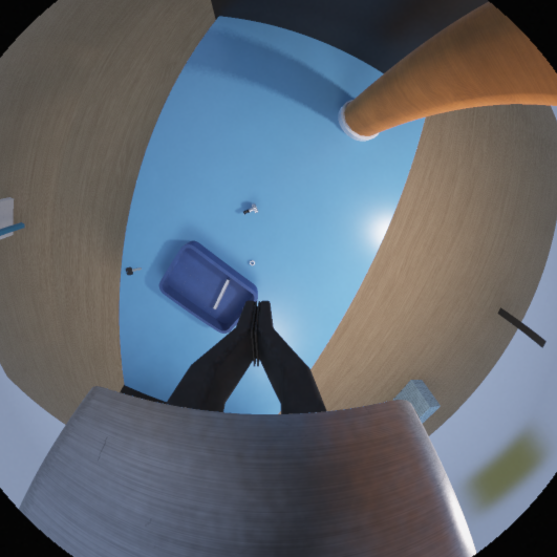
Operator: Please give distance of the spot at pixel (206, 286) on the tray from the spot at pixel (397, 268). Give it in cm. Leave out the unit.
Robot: 122
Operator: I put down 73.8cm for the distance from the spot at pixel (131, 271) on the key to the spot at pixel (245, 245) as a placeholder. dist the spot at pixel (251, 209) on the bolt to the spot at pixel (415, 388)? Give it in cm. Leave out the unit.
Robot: 223.4
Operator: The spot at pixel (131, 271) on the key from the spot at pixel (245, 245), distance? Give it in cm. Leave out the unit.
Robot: 27
